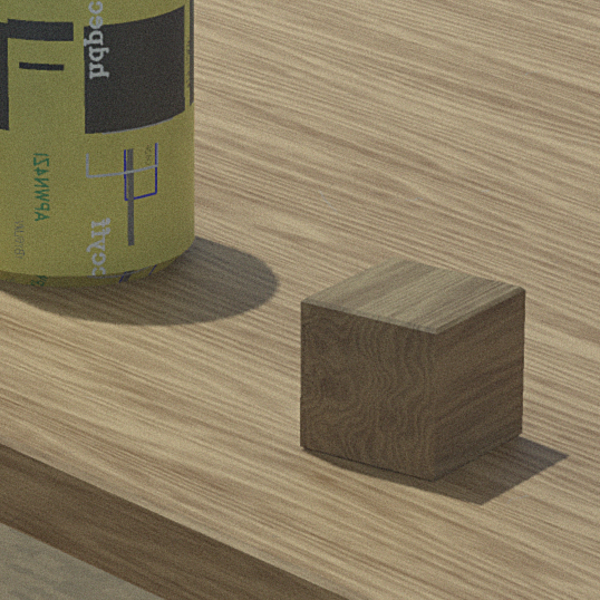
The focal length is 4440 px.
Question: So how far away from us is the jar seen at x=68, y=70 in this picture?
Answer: 1.47 m

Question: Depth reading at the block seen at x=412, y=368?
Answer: 1.32 m

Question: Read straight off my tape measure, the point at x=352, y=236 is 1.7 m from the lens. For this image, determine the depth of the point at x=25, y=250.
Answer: 1.63 m

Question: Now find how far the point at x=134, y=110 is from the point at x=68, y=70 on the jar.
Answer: 0.03 m

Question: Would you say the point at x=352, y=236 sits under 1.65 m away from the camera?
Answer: no

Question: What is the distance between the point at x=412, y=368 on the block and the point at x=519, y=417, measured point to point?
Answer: 0.06 m

